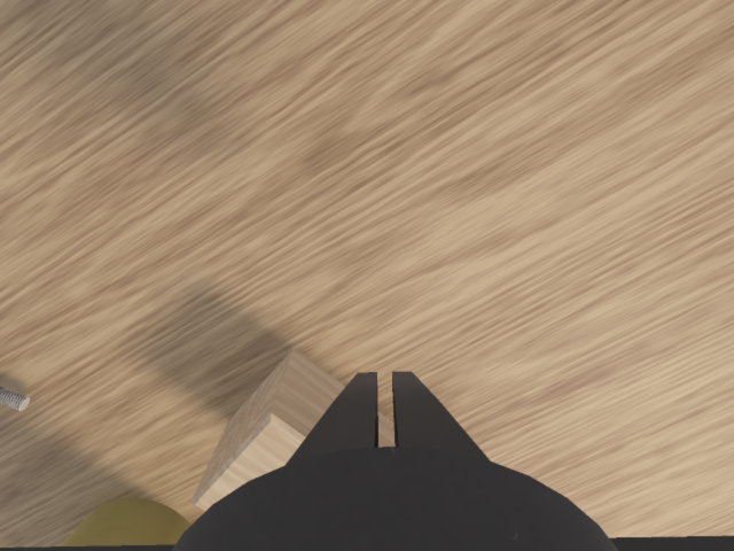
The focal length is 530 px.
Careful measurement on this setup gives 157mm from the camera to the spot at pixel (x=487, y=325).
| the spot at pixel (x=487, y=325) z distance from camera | 157mm |
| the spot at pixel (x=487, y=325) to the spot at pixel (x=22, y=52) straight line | 145mm |
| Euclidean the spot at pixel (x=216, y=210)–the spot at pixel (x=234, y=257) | 14mm |
